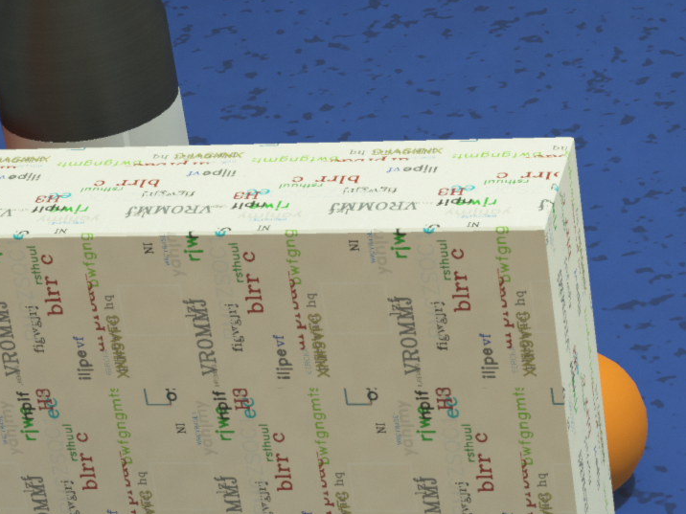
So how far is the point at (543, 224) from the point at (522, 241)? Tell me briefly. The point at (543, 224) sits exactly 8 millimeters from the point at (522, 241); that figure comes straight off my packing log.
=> According to the information above, 8 millimeters.
